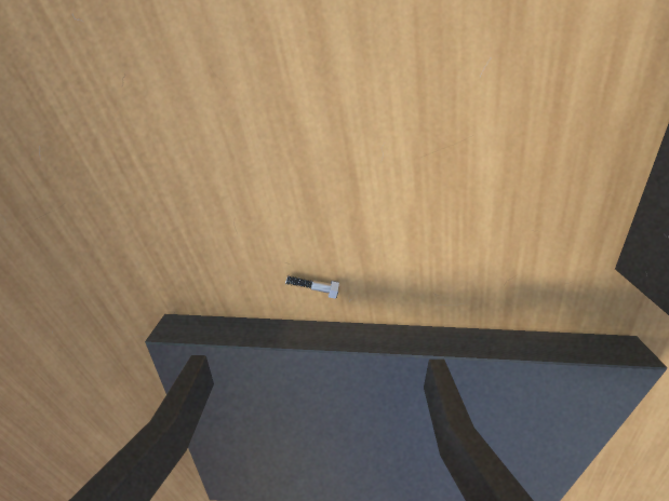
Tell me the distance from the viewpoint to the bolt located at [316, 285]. Estimated at 0.156 meters.
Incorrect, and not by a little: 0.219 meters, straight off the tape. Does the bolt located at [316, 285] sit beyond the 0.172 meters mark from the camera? yes
